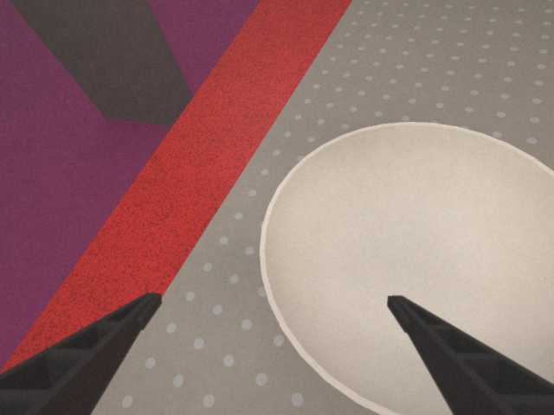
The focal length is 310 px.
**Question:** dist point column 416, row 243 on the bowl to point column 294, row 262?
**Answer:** roughly 3.4 inches

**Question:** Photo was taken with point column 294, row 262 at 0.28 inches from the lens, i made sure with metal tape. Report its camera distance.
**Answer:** Roughly 7.9 inches. The 0.28 inches figure must have the wrong number or unit.

